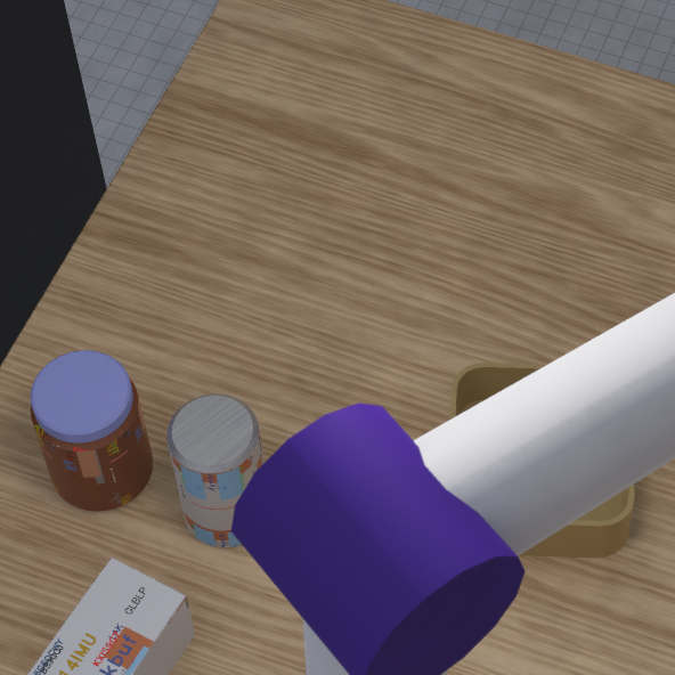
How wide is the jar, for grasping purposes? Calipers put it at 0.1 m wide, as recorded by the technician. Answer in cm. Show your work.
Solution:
Physical size: about 10.0 cm (from the question)
No estimate is needed, so the answer is 10.0 cm.
